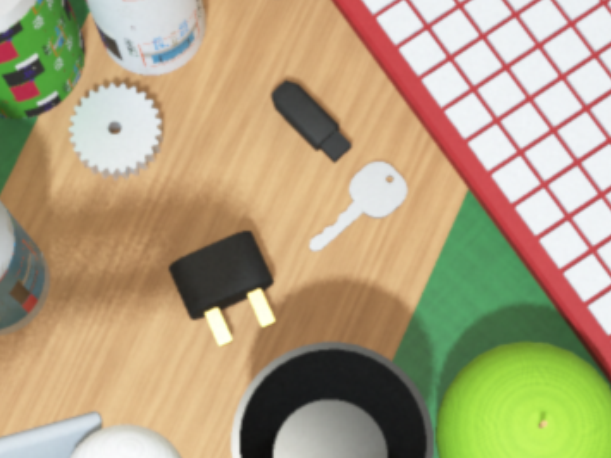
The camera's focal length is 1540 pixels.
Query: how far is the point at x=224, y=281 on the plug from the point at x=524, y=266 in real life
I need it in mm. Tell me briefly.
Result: Estimated: 144 millimetres.
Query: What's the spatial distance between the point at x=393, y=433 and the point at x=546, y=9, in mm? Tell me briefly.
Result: I'd say 218 millimetres.
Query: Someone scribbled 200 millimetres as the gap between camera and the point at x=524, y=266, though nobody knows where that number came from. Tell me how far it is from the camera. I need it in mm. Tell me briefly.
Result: Approximately 742 millimetres.
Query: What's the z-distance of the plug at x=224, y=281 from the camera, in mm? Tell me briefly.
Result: Somewhere near 716 millimetres.
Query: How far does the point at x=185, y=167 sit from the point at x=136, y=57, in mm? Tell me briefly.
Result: About 59 millimetres apart.
